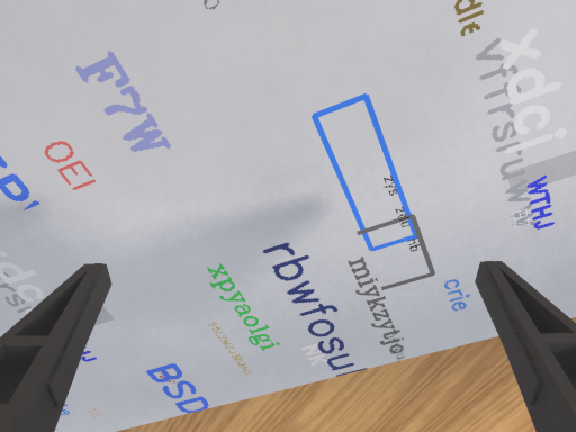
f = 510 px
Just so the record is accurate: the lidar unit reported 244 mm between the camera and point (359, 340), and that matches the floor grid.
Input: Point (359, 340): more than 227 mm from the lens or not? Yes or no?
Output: yes
